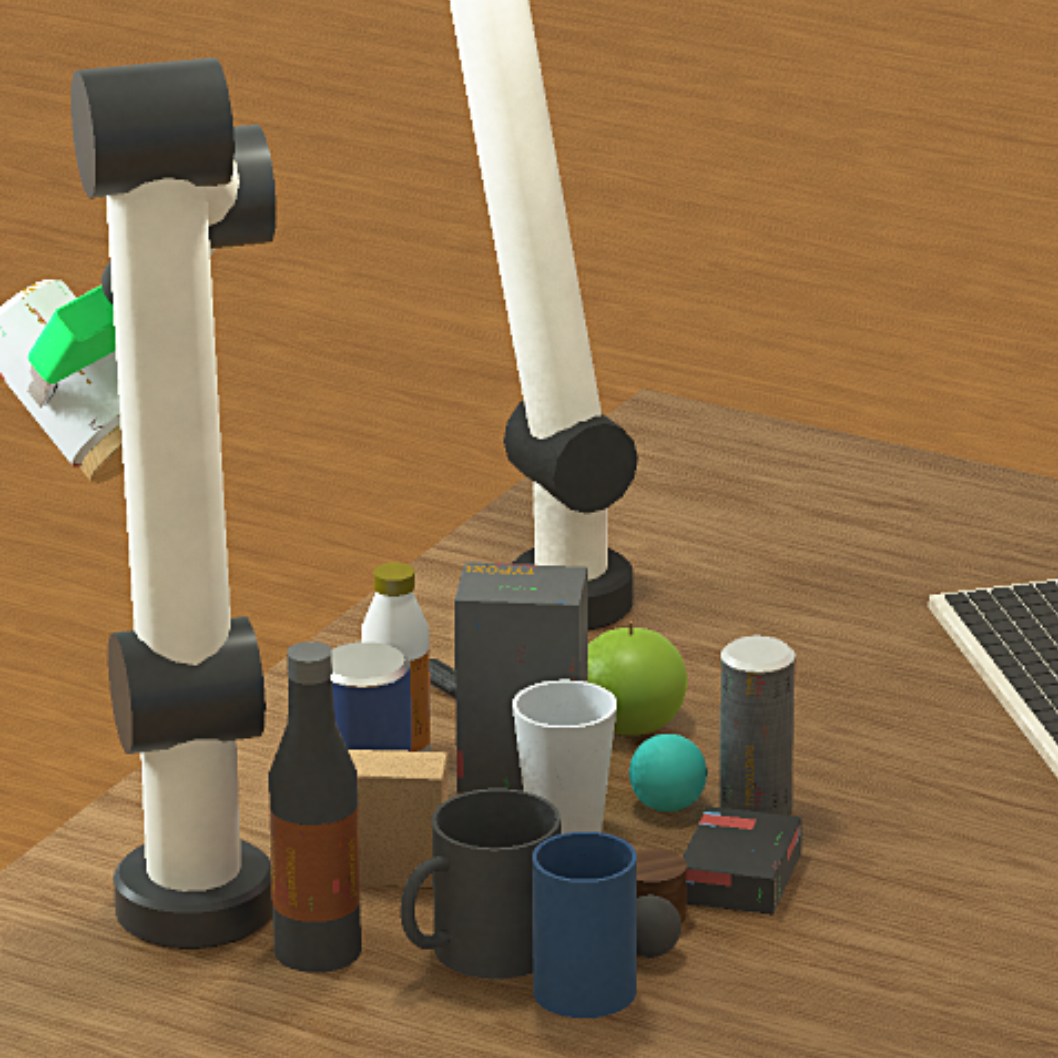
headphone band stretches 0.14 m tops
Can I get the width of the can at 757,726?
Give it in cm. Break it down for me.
Distance: about 364.8 cm
Edge pixels: (721, 726), (792, 726)
Apparent span = 792 - 721 = 71 px
Focal length: about 5090 px
Real span = distance * apparent span / focal length = 364.8 * 71 / 5090 = 5.1 cm
